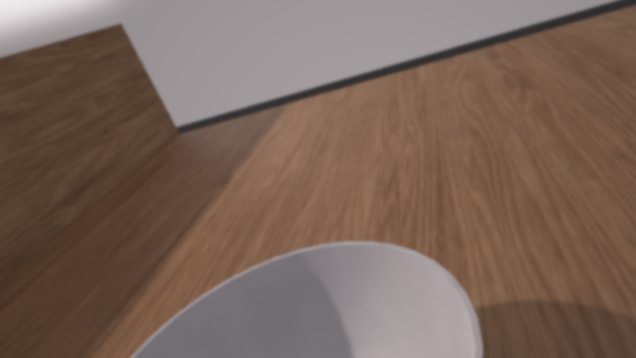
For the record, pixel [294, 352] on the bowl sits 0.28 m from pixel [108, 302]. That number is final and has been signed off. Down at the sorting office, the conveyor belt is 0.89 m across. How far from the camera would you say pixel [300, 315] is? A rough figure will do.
It's 0.31 m away.

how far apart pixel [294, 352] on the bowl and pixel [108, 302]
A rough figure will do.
I get 0.28 m.

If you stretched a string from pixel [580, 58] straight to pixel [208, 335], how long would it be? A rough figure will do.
I get 0.65 m.

